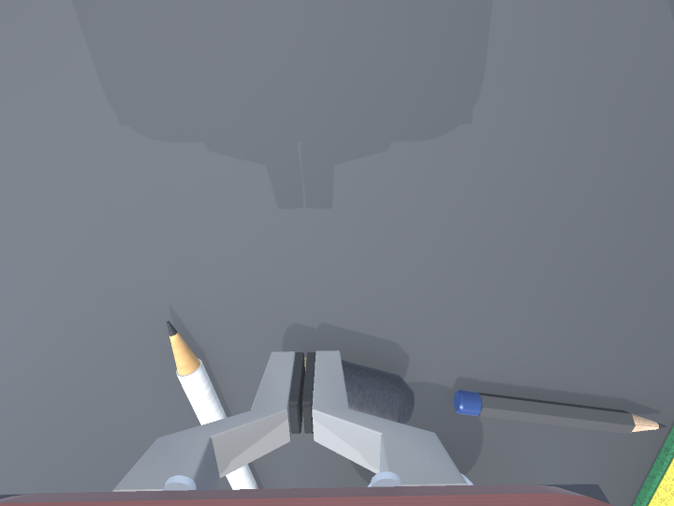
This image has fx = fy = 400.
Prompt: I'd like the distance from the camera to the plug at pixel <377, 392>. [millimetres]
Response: 162 millimeters

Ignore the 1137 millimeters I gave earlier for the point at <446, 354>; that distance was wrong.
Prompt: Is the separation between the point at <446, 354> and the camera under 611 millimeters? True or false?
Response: True

